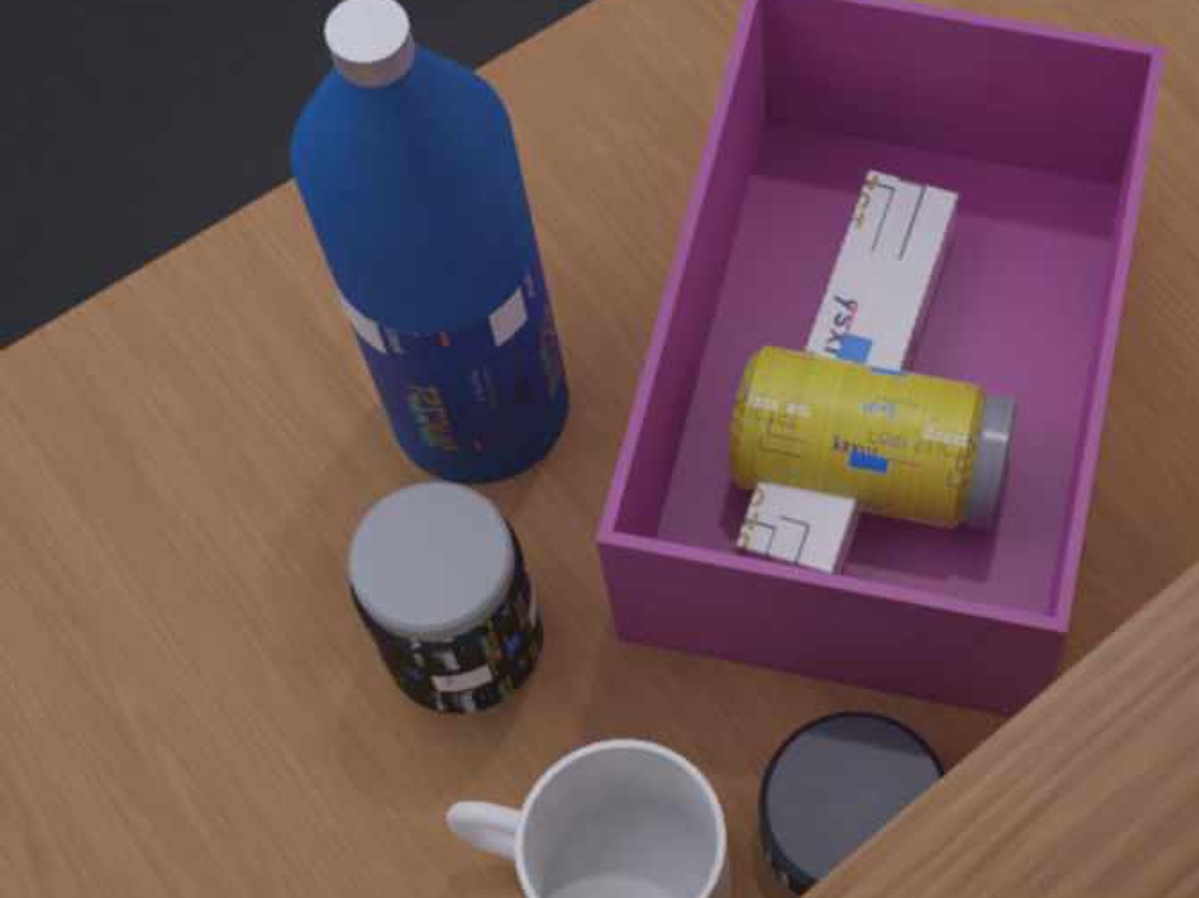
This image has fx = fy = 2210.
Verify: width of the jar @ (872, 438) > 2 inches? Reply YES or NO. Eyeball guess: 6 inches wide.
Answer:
YES
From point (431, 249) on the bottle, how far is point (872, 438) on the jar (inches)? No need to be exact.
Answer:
9 inches
